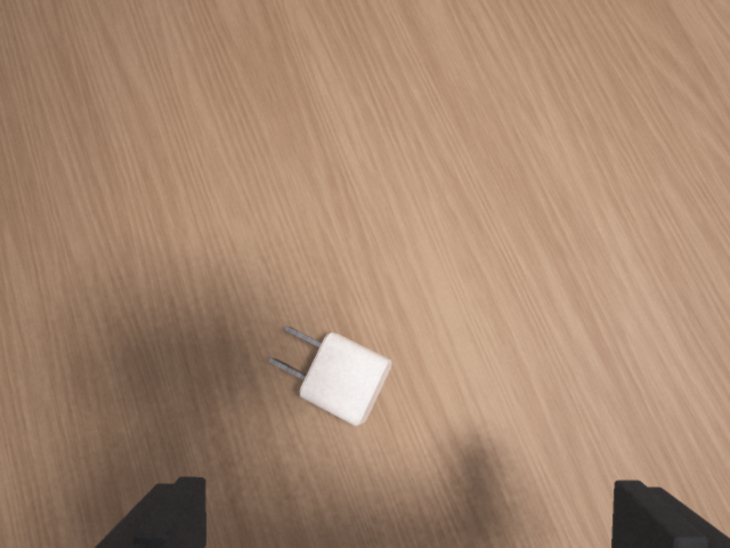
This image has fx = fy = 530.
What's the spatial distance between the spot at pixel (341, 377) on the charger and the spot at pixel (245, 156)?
About 0.101 m
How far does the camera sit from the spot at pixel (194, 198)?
About 0.219 m
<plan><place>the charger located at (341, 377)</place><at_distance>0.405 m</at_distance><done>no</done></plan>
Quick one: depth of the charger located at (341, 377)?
About 0.178 m
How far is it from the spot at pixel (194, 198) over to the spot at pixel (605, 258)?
About 0.161 m
